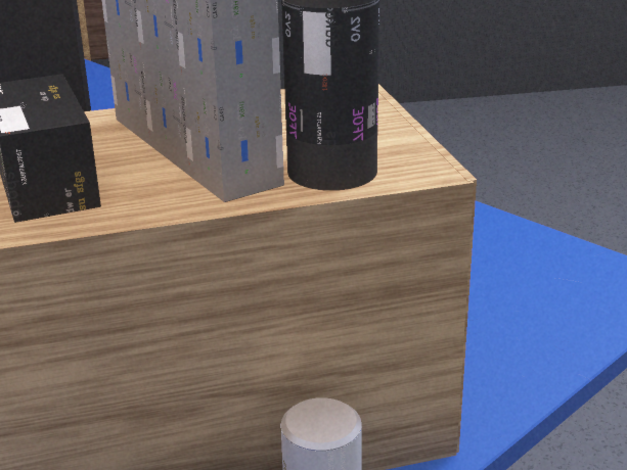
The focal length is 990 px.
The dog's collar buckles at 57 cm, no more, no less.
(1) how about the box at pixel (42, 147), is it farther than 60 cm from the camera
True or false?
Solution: true
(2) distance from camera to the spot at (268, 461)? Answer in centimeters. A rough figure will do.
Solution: approx. 89 cm
